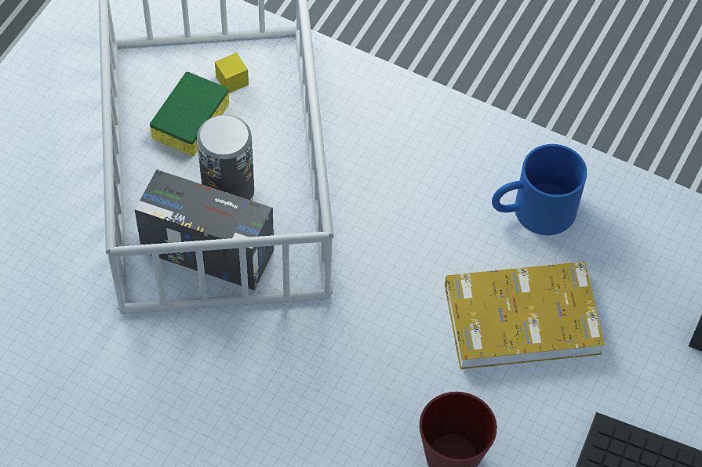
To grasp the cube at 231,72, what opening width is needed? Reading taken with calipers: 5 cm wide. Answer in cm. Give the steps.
True size: about 5.0 cm (as stated)
No estimate is needed, so the answer is 5.0 cm.
